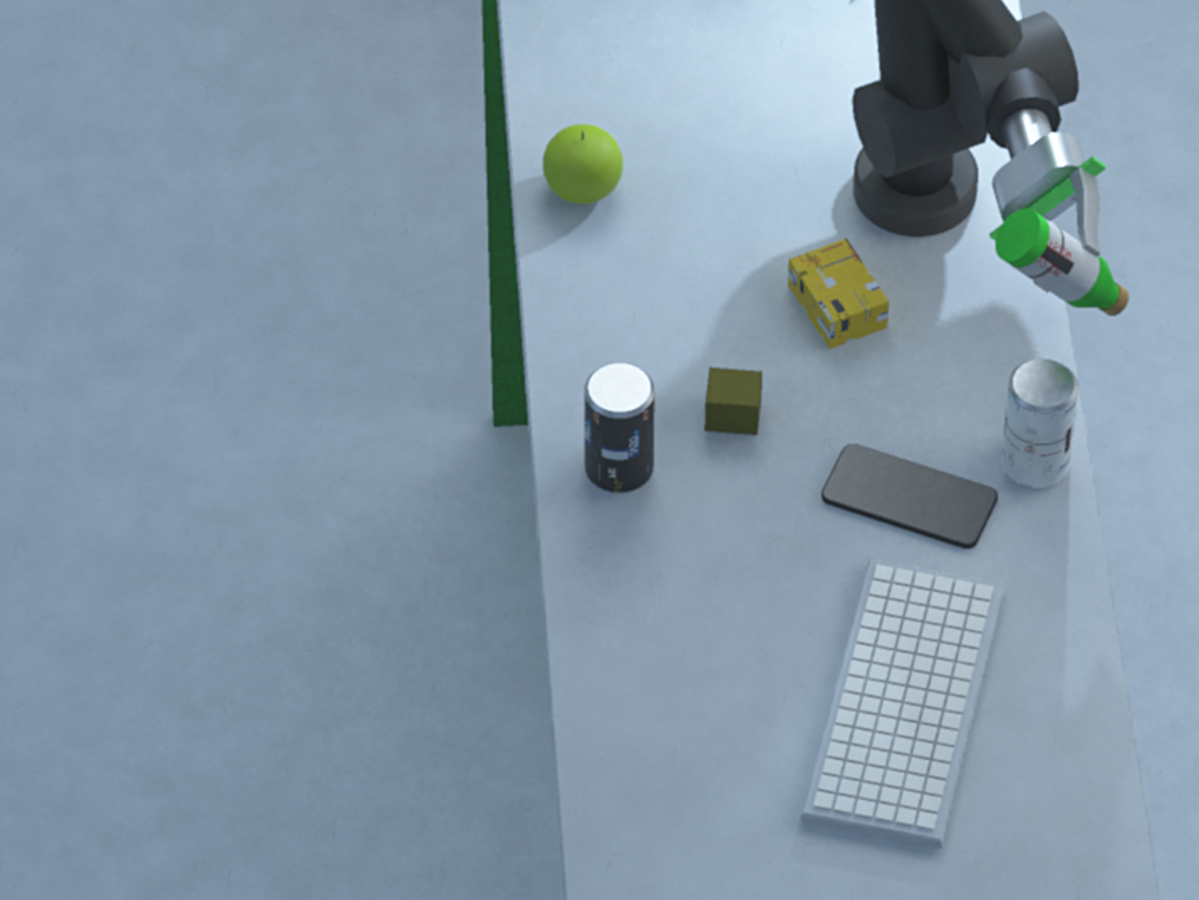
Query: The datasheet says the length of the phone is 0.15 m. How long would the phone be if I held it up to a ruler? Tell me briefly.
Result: Along its longest axis, the phone measures 0.15 m.
